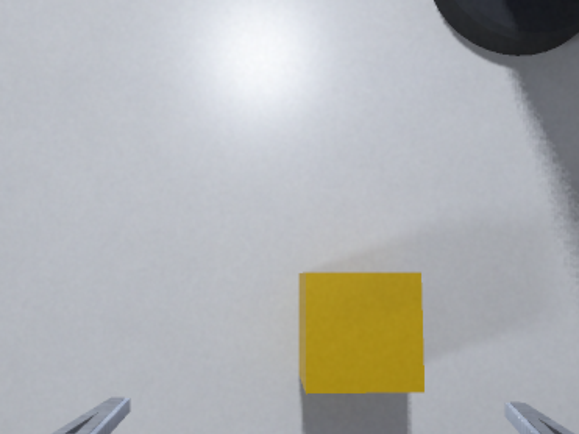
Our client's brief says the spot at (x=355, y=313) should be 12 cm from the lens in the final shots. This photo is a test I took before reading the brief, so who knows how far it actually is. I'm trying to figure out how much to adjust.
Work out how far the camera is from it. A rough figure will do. 21 cm
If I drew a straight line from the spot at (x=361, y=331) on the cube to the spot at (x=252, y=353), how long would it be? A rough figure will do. 6 cm
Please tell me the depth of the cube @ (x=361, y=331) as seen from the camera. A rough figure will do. 21 cm
